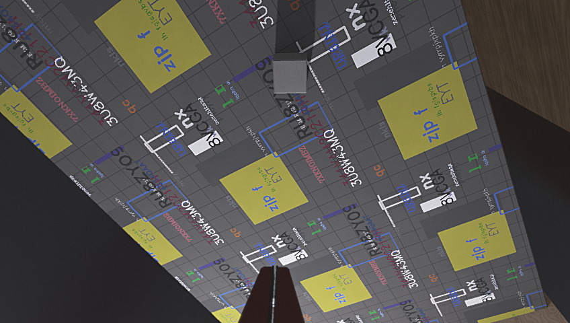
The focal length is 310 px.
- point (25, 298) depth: 2102 mm
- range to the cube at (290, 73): 335 mm
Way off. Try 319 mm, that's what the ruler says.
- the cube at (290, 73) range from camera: 319 mm
